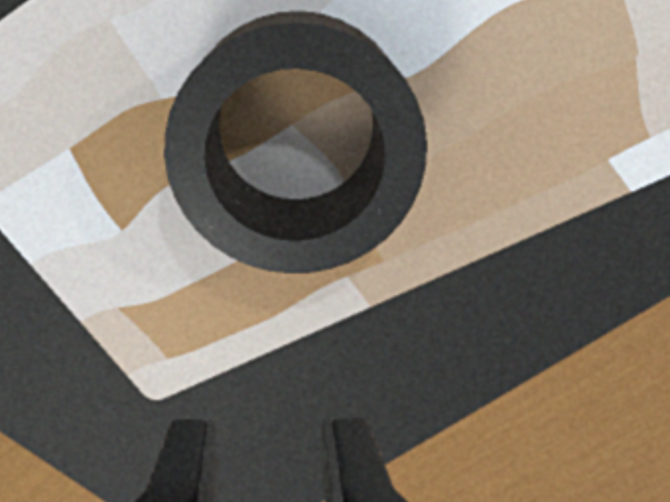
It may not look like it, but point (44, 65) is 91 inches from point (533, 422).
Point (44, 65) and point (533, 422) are 91 inches apart.
